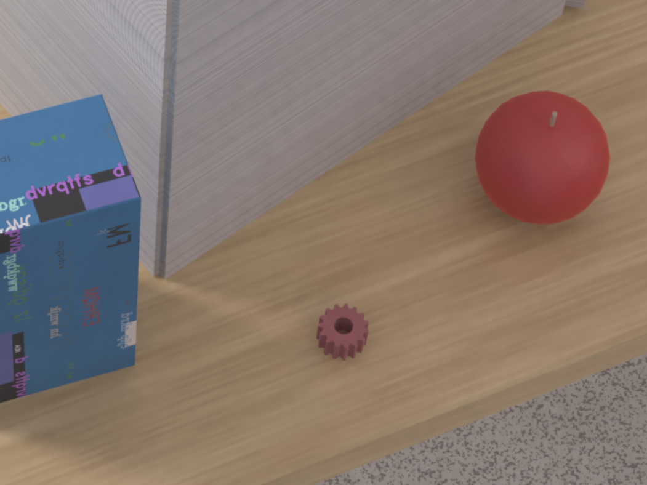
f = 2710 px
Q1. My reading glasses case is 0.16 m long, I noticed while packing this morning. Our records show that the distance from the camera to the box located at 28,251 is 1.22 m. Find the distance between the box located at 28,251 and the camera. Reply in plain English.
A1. The depth of the box located at 28,251 is 1.22 m.

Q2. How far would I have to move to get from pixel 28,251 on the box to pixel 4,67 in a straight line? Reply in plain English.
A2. Between pixel 28,251 on the box and pixel 4,67, the distance is 0.2 m.

